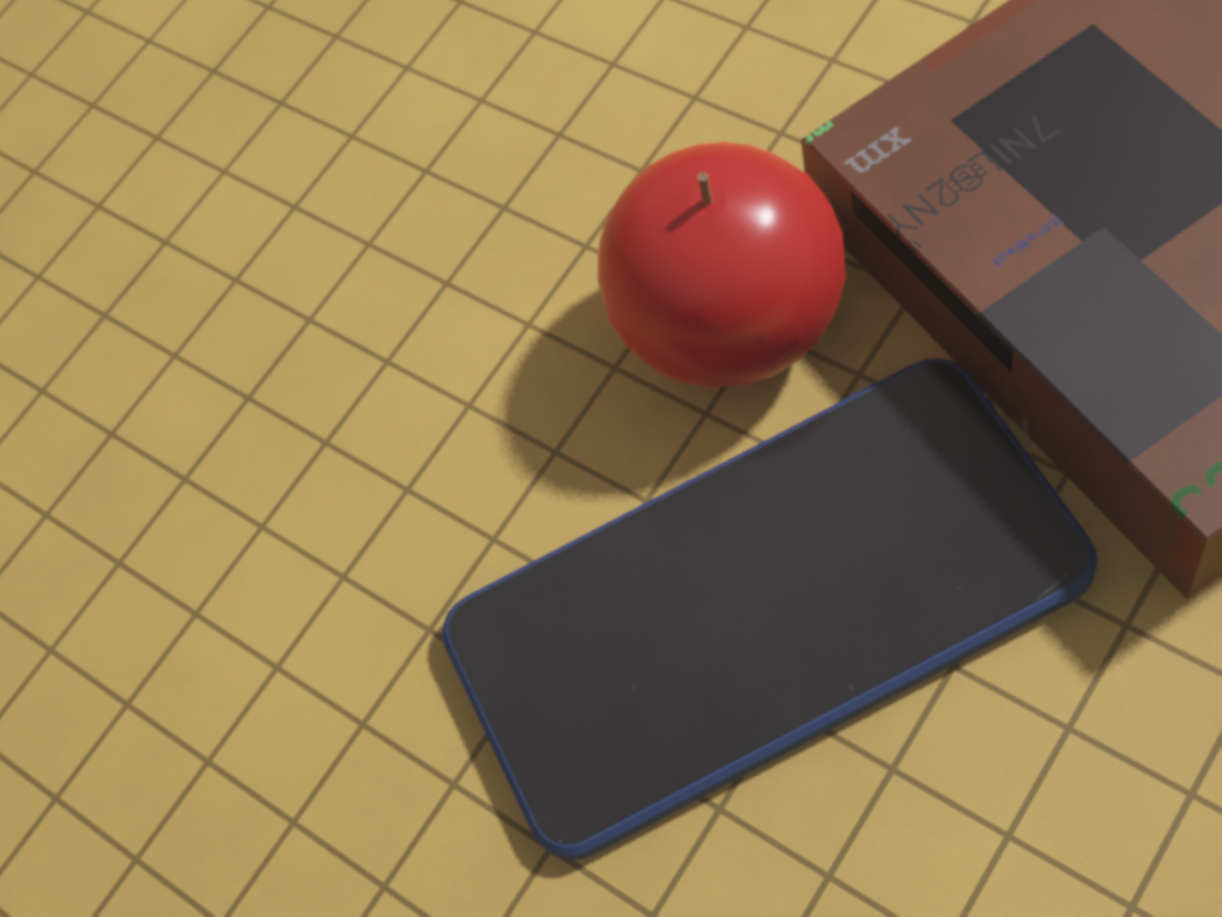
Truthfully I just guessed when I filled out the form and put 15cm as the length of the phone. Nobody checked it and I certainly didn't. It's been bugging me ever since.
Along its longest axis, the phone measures 14.6cm.
